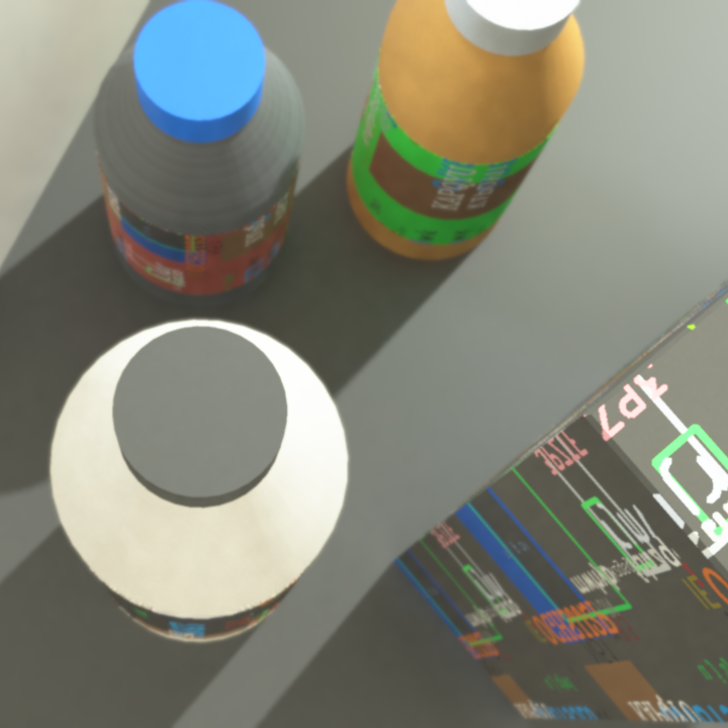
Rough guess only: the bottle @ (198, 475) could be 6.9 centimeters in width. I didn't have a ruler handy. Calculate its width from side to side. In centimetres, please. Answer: 6 centimeters
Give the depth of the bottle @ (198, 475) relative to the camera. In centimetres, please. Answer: 23.6 centimeters
